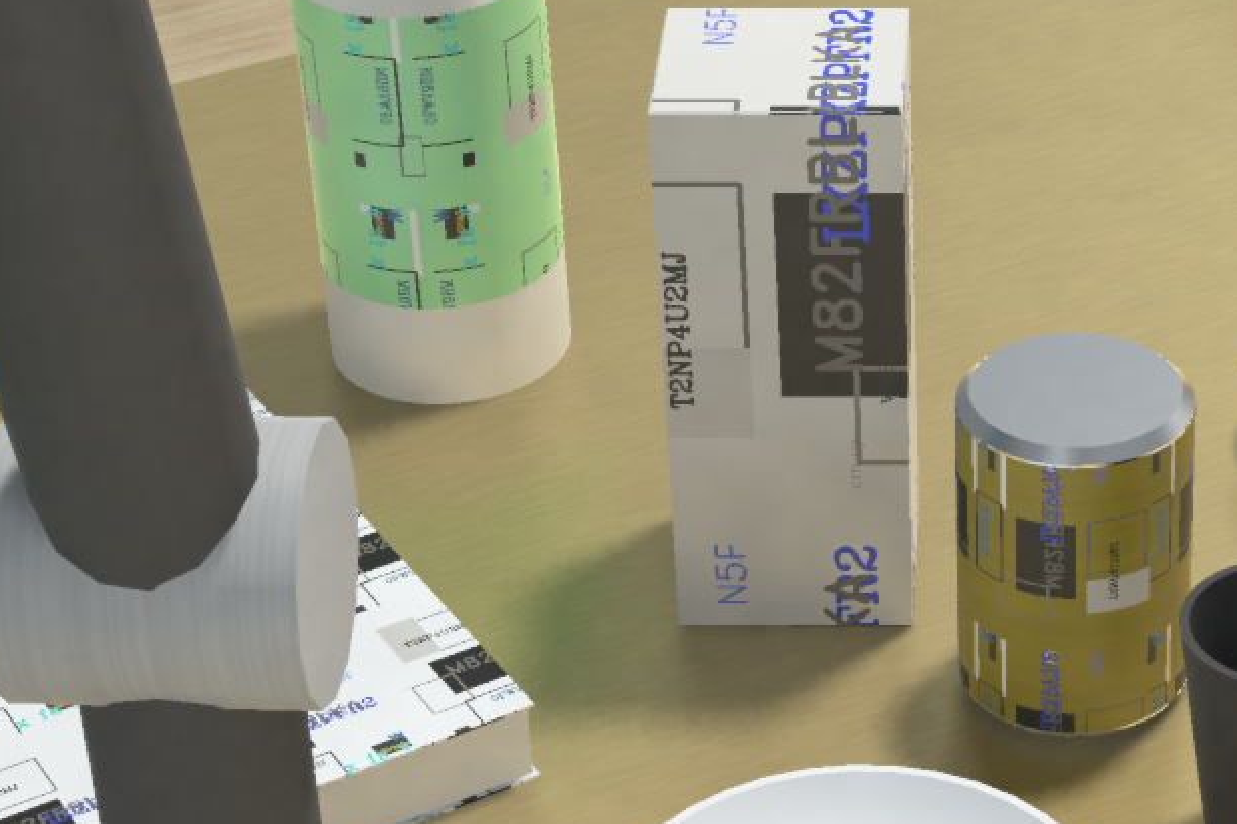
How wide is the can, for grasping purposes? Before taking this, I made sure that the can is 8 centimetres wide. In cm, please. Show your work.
Physical size = 8.0 cm (from the question)
So the width is 8.0 cm.
